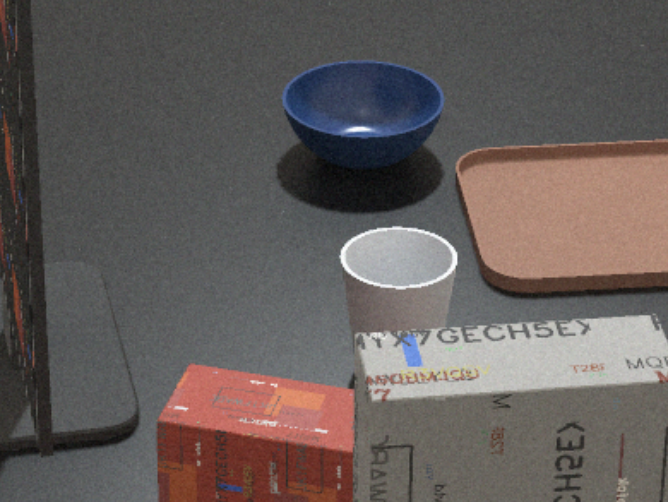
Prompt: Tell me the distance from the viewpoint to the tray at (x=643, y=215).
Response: 2.19 meters

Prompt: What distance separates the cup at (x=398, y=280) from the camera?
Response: 2.01 meters

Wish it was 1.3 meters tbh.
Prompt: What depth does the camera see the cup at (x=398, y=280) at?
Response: 2.01 meters

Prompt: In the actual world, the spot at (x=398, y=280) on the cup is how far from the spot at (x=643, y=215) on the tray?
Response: 0.27 meters

